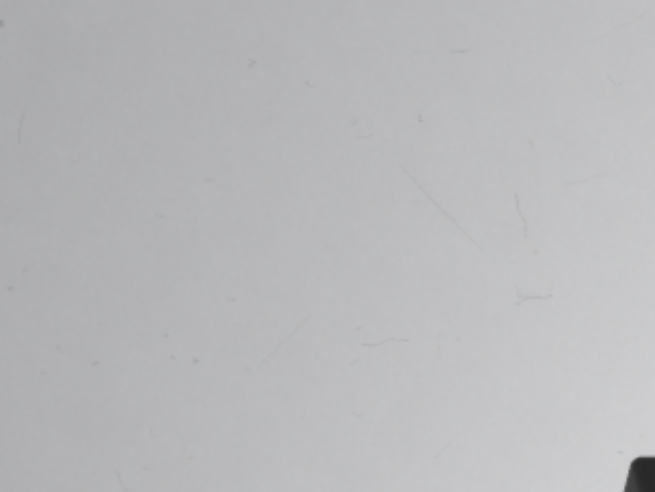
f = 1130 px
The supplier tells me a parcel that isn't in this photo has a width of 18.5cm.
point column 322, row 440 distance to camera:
32.1cm
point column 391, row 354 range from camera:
30.5cm
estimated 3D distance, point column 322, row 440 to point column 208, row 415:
3.3cm
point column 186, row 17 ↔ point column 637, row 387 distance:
15.8cm
